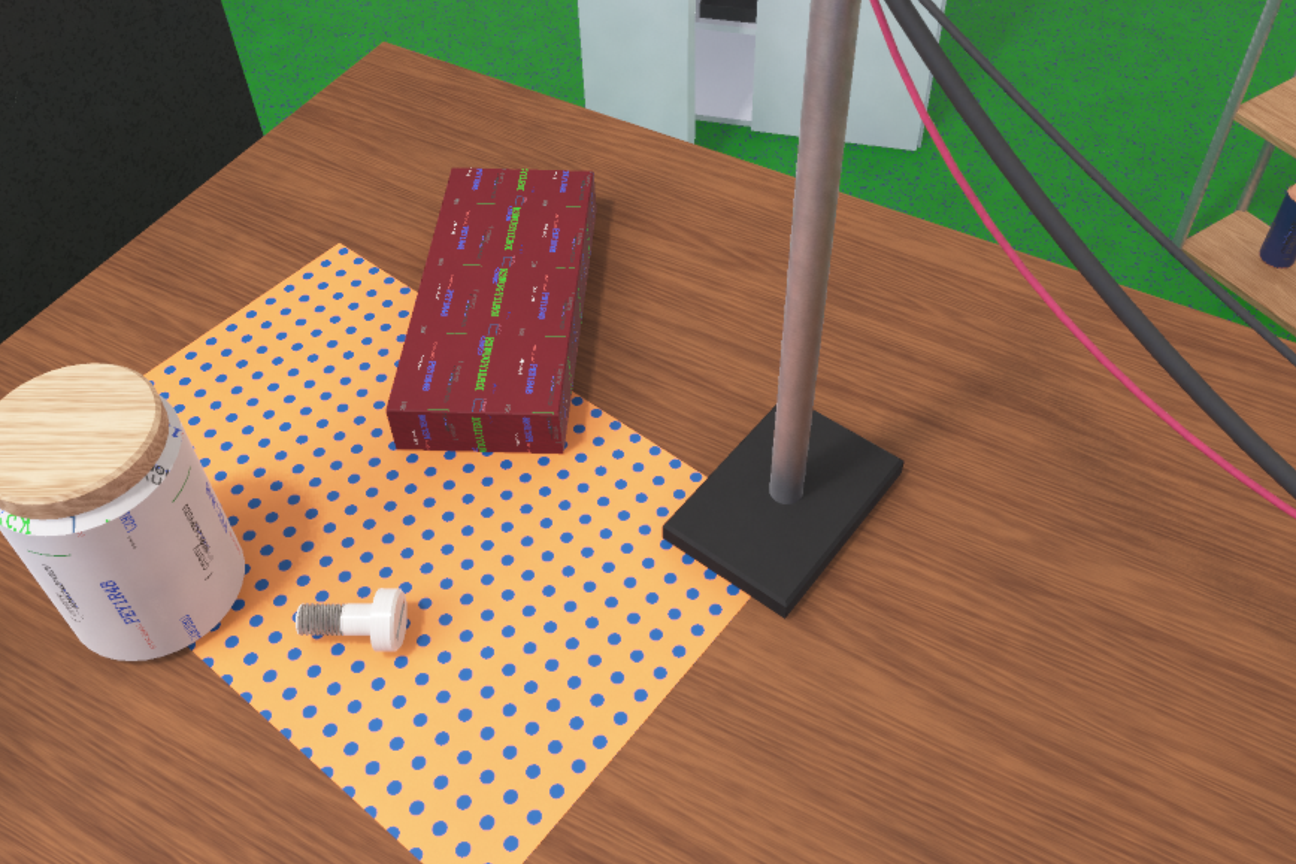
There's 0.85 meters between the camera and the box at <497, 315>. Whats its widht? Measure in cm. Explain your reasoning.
Depth = 85.0 cm (given)
Endpoints: (417, 299), (580, 321)
Size in the image = √((580 − 417)² + (321 − 299)²) = 164 px
Focal length ≈ 1200 px
Actual size = depth × size in the image ÷ focal length = 85.0 × 164 ÷ 1200 = 11.6 cm
